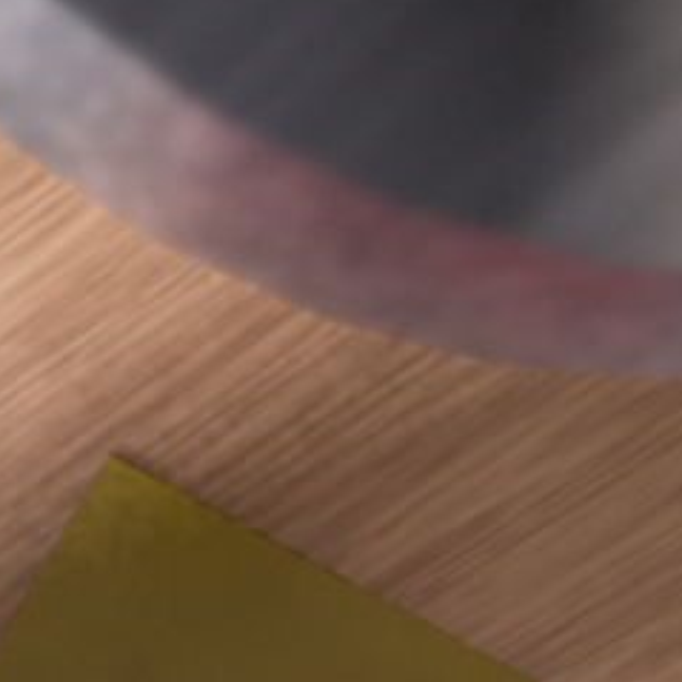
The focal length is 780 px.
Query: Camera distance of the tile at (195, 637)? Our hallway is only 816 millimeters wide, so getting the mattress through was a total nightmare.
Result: 141 millimeters
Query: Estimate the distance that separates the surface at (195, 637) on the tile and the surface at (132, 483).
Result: 33 millimeters
